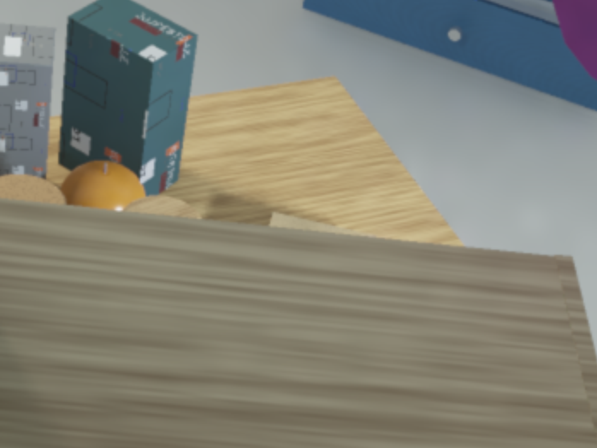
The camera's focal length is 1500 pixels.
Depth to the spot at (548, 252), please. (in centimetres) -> 258.3 cm
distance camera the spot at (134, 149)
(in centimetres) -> 134 cm
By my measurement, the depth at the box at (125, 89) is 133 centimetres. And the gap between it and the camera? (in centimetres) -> 133 cm
